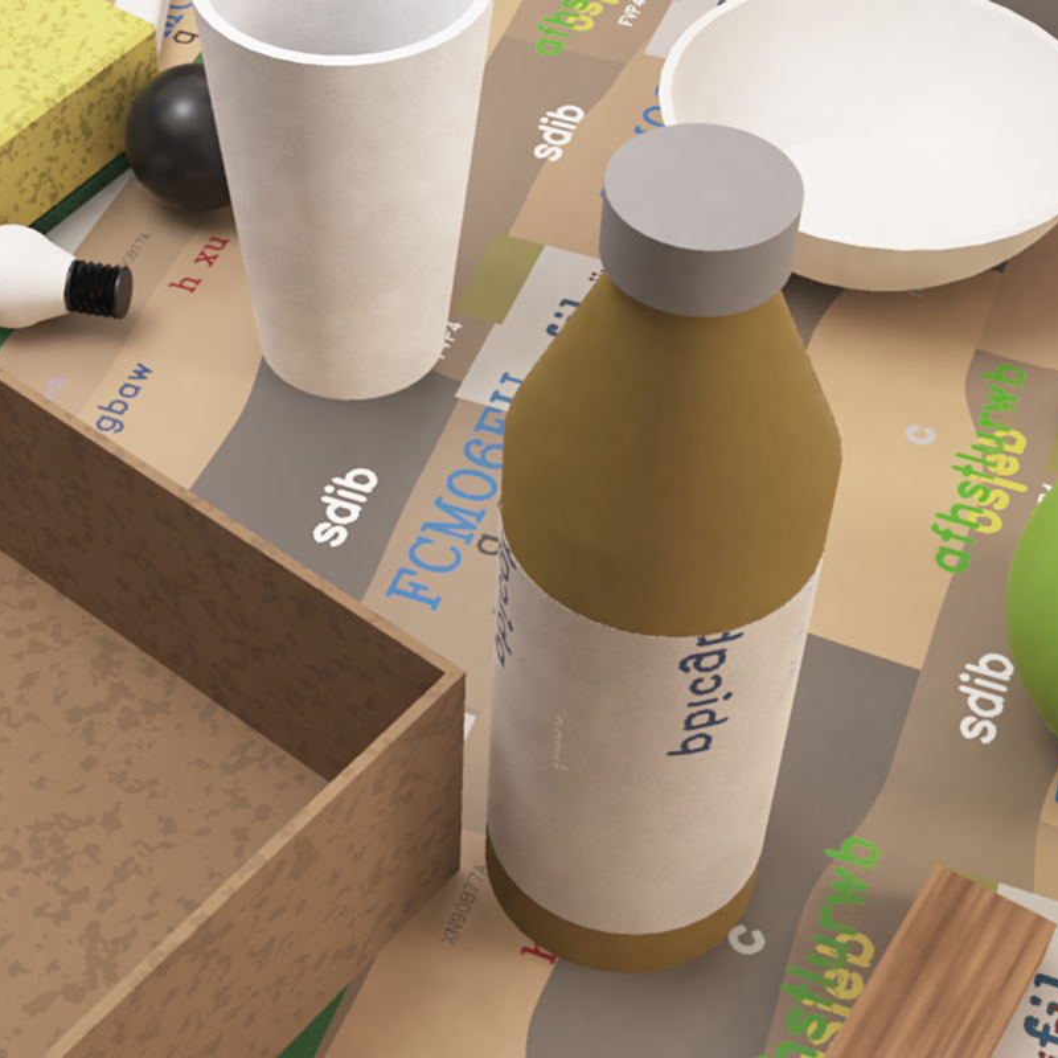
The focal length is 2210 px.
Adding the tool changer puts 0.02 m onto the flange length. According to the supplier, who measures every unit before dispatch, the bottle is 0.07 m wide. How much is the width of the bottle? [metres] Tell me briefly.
The bottle has a width of 0.07 m.

